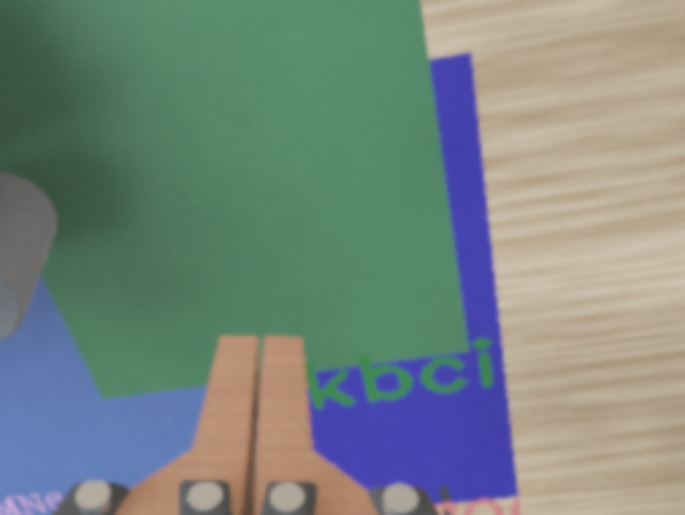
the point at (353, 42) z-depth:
6.7 inches
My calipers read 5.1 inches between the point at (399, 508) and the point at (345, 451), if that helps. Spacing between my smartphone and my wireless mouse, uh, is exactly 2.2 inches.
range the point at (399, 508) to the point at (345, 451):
5.1 inches
